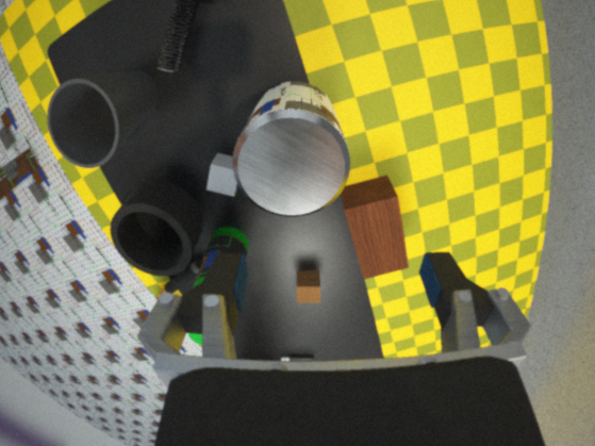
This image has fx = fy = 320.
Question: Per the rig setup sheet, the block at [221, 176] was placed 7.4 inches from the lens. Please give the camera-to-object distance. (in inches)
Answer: 7.4 inches.

